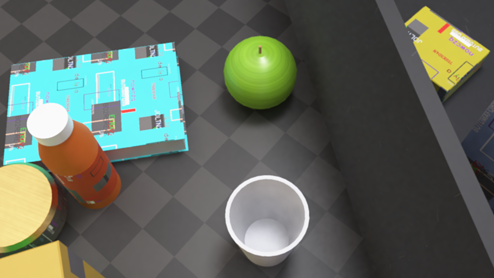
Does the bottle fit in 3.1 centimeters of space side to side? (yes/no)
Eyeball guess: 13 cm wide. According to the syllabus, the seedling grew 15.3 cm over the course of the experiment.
No
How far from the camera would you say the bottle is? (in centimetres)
Around 40.7 centimeters
